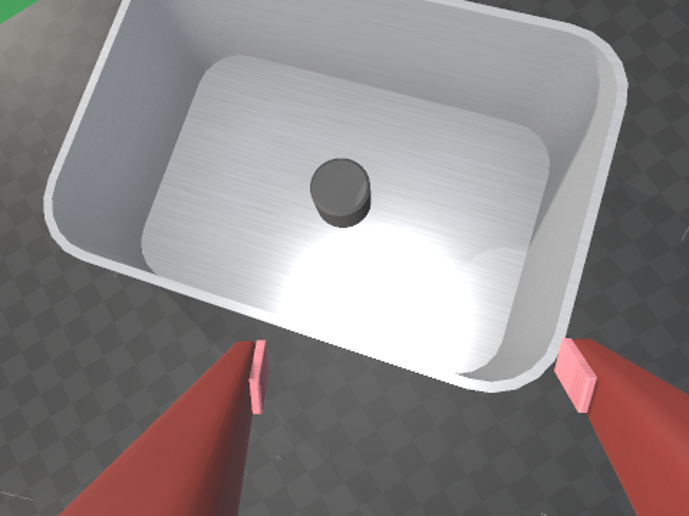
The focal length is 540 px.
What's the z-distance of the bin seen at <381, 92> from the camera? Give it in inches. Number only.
10.2
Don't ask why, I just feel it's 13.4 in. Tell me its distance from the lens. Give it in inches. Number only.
10.2
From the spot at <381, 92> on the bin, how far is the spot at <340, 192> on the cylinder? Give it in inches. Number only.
2.5
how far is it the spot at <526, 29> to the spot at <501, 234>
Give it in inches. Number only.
3.5
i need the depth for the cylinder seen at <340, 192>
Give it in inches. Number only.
8.9
